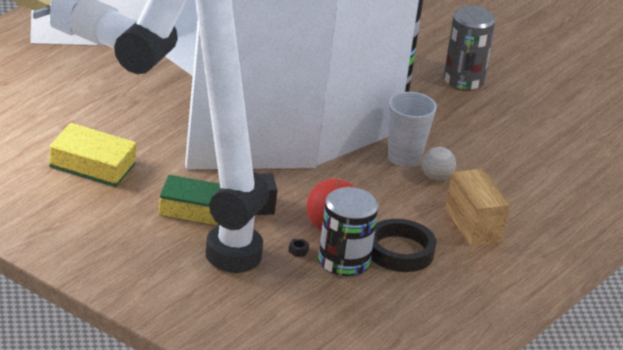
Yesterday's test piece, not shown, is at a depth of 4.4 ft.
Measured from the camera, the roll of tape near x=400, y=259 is 11.2 ft away.
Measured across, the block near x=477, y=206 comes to 0.3 ft.
